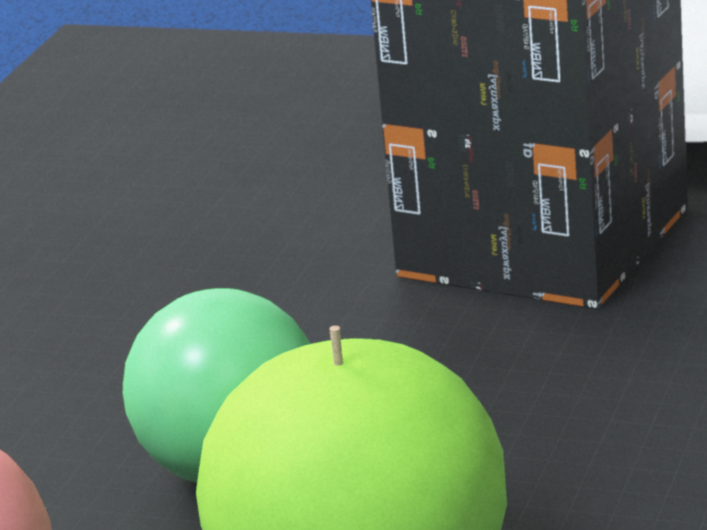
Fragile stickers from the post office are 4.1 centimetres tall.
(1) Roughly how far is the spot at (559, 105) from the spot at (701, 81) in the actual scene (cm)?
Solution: 18.7 centimetres
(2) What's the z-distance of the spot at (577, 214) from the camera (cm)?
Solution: 79.6 centimetres
